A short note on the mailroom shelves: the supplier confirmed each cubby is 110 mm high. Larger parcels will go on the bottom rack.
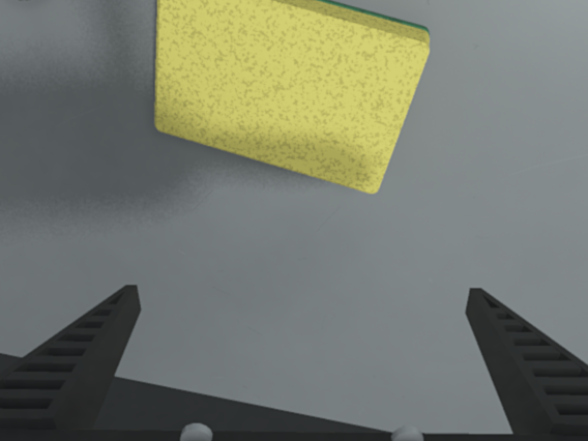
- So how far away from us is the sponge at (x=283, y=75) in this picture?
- 204 mm
